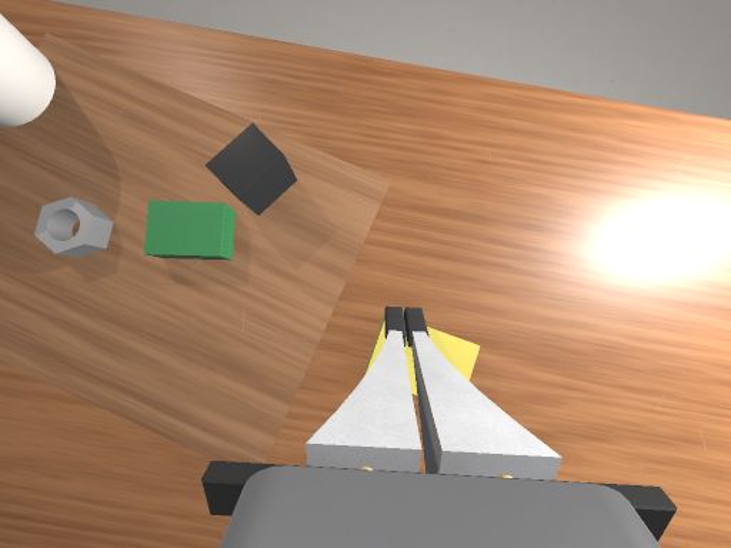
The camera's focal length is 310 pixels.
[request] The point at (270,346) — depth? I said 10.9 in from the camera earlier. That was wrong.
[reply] approximately 8.1 in
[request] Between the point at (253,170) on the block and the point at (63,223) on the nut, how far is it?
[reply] approximately 5.5 in
